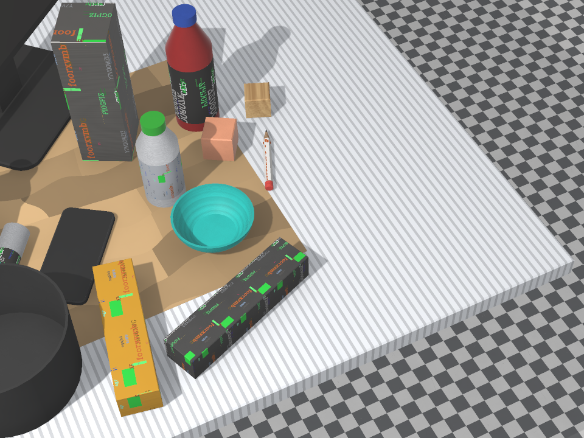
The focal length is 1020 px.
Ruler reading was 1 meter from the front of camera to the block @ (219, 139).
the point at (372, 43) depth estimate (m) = 1.13
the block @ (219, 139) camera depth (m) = 1
